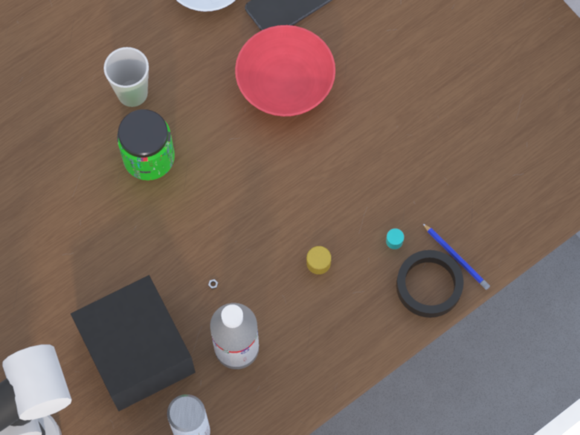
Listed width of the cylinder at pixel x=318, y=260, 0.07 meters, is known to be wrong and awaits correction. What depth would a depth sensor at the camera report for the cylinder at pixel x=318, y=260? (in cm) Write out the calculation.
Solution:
True span ≈ 3.7 cm
Opposite edges: (306, 260), (330, 260)
Span in pixels = 330 - 306 = 24 px
Focal length ≈ 1440 px
Depth = focal length · true span / span in pixels = 1440 · 3.7 / 24 = 222.0 cm
